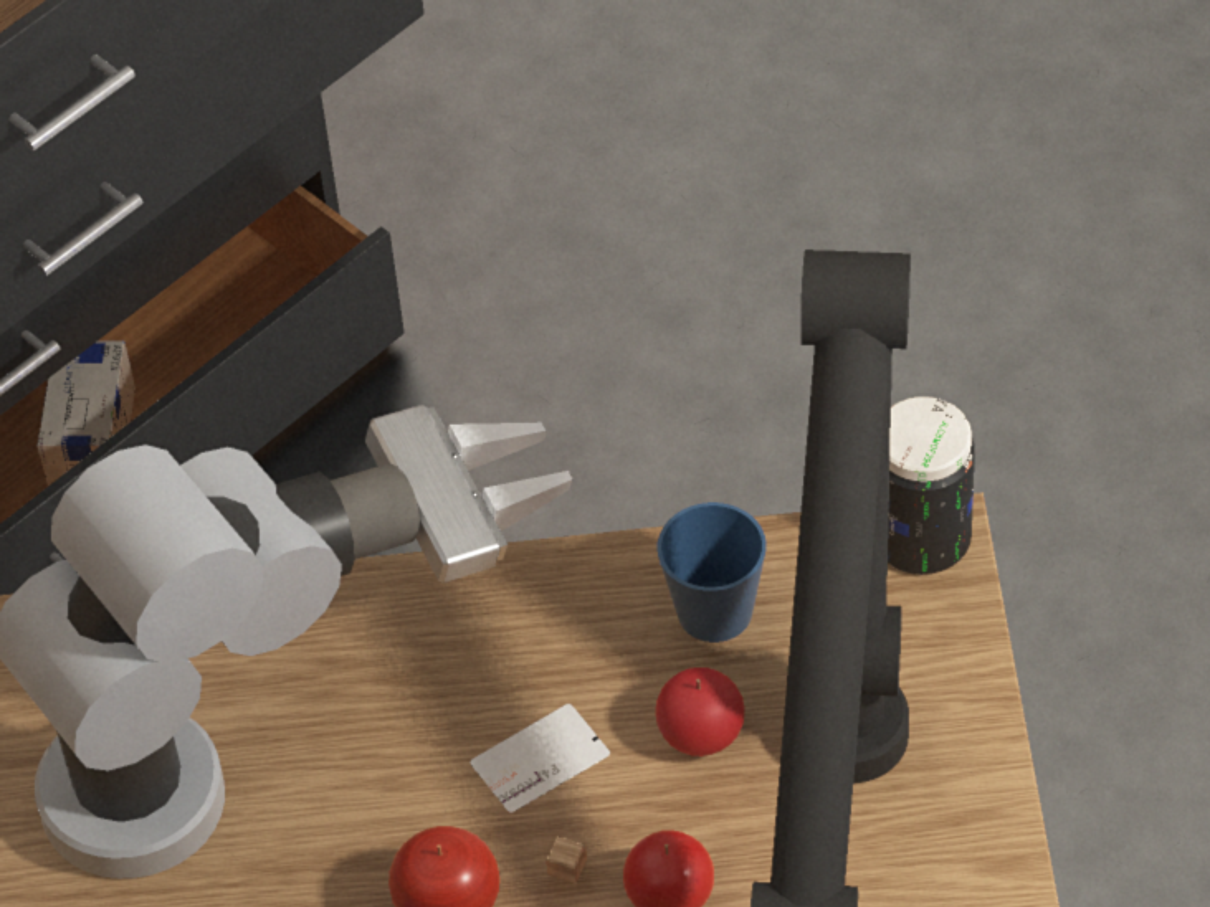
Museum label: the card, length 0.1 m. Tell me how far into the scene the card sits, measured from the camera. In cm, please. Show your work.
Real size = 10.0 cm (from the question)
Opposite edges: (490, 787), (590, 728)
Size in pixels = √((590 - 490)² + (787 - 728)²) = 116 px
Focal length ≈ 4140 px
Distance from the camera = focal length · real size / size in pixels = 4140 · 10.0 / 116 = 356.9 cm
